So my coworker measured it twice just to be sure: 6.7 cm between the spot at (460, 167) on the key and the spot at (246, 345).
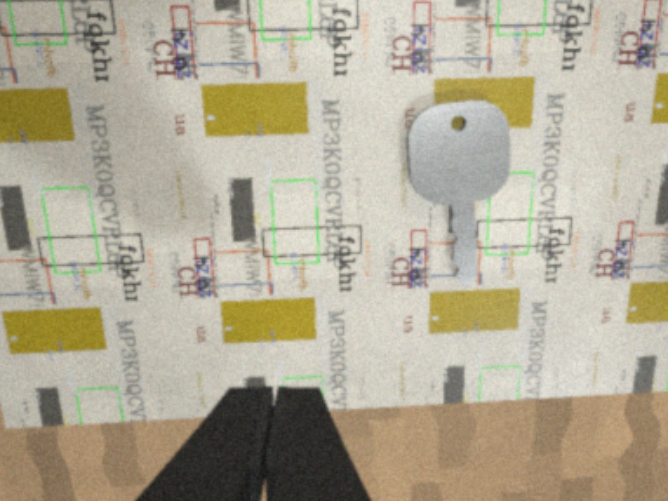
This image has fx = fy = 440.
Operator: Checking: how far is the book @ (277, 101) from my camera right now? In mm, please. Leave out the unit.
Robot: 94
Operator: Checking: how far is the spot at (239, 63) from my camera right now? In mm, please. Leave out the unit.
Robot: 90
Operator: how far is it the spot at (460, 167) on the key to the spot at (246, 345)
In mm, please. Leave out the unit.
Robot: 67
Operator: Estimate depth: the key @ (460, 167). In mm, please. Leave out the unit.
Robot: 98
